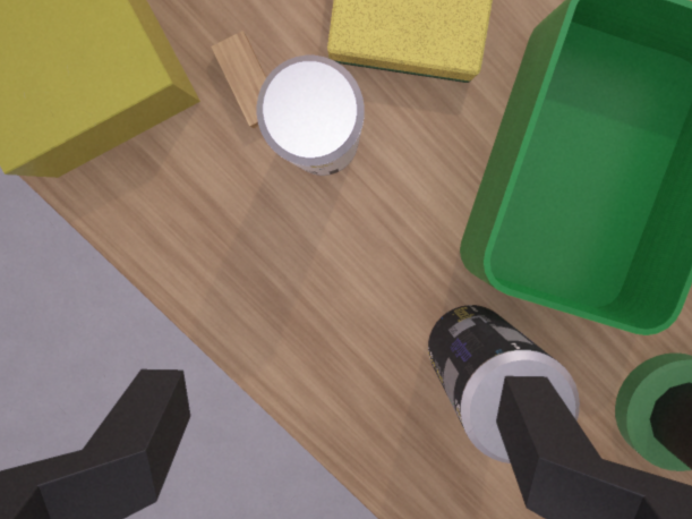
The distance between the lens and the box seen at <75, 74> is 310 mm.
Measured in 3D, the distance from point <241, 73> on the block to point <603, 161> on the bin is 274 mm.
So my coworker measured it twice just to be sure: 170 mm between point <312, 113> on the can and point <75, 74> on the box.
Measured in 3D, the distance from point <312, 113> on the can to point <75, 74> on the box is 170 mm.
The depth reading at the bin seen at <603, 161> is 368 mm.
